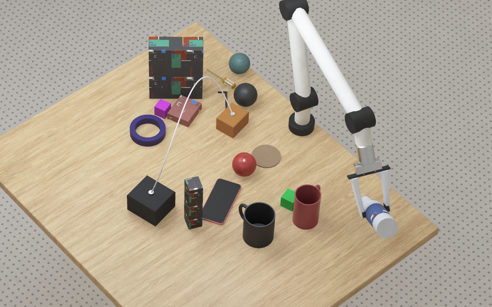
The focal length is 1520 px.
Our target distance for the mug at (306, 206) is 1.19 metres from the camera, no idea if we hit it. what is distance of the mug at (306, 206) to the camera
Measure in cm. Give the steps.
True size: about 7.2 cm
Opposite edges: (293, 205), (319, 207)
Size in pixels = sqrt((319 - 293)^2 + (207 - 205)^2) = 26 px
Distance from the camera = focal length * true size / size in pixels = 1520 * 7.2 / 26 = 420.9 cm
